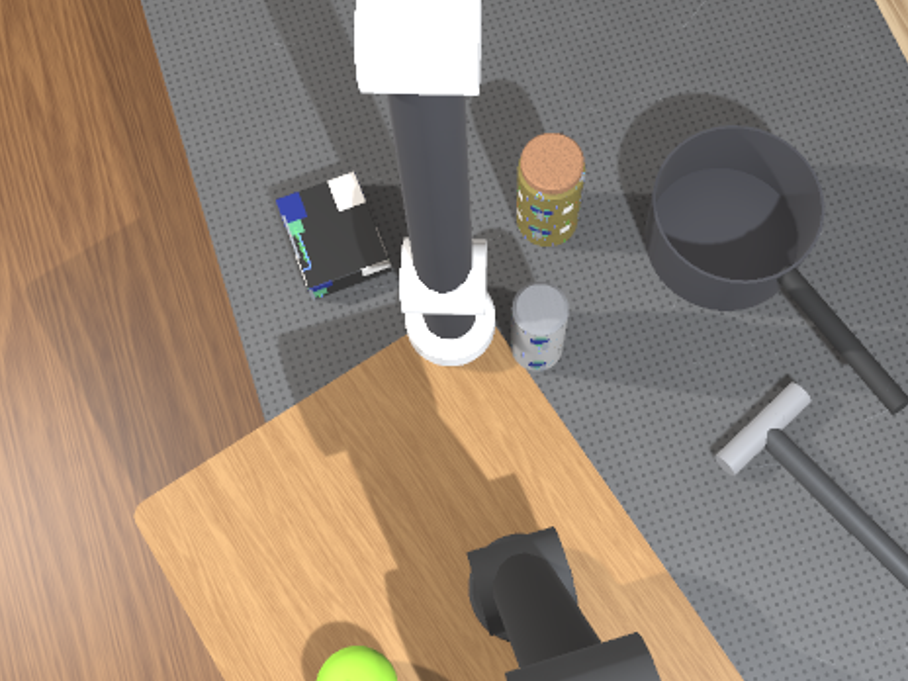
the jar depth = 45.4 inches
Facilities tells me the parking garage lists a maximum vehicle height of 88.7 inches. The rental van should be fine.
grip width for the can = 1.9 inches
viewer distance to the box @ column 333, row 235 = 49.8 inches
